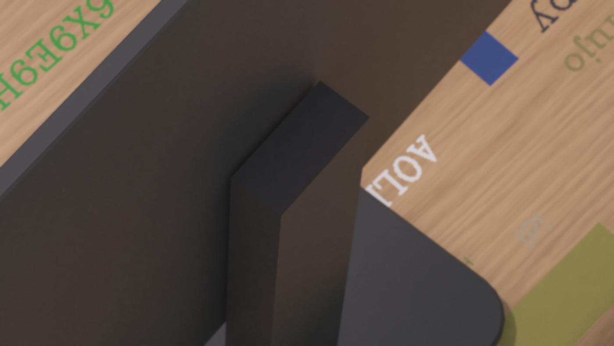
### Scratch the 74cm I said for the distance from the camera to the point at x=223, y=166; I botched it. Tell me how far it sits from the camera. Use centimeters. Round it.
99cm

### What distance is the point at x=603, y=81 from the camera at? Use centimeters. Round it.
135cm

